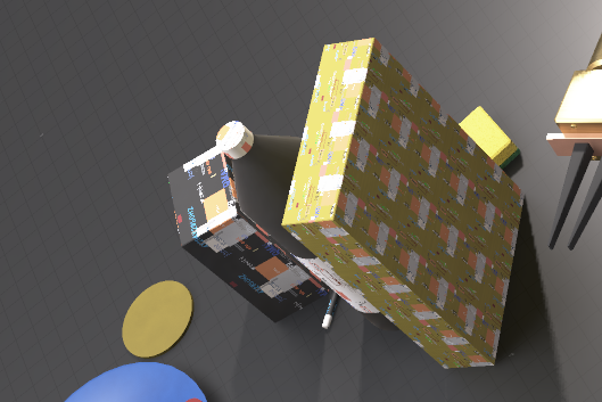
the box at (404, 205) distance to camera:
2.03 m.
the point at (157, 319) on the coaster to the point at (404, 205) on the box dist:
0.46 m.
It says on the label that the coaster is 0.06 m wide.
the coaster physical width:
0.06 m.
